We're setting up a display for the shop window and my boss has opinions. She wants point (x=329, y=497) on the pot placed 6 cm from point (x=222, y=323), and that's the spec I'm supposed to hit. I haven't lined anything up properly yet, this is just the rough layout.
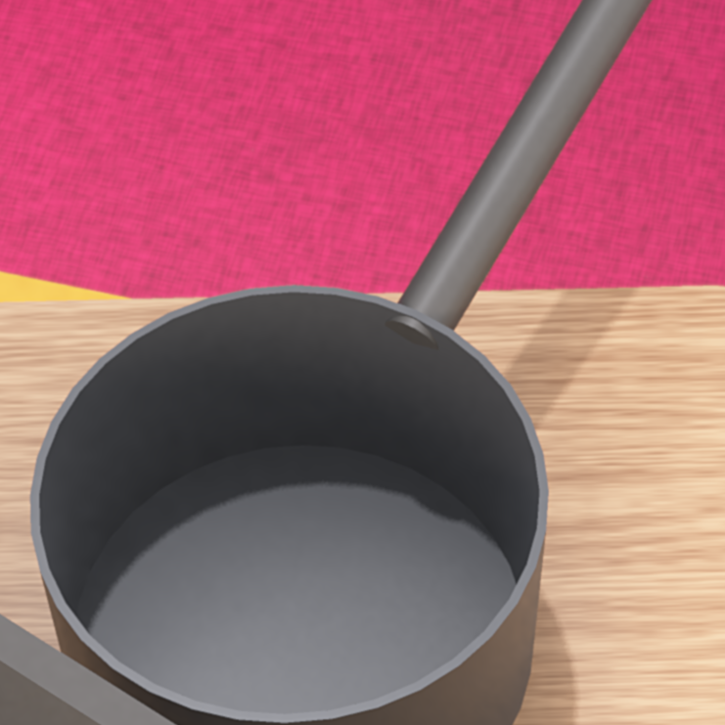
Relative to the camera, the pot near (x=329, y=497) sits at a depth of 111 cm.
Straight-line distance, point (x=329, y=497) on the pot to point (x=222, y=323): 9 cm.
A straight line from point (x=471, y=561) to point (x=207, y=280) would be 114 cm long.
